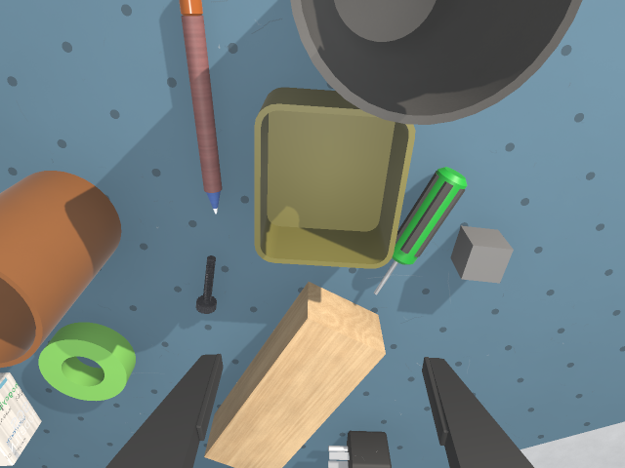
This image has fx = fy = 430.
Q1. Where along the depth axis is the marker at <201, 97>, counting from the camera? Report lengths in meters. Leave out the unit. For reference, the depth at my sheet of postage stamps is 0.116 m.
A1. 0.234

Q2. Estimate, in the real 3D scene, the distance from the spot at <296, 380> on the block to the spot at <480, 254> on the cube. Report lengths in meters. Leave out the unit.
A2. 0.15

